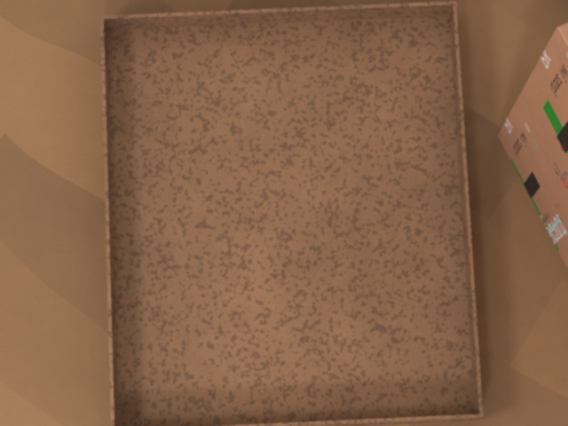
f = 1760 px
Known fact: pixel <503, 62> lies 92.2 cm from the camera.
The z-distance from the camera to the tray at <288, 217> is 90.3 cm.
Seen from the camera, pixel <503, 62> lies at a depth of 92.2 cm.
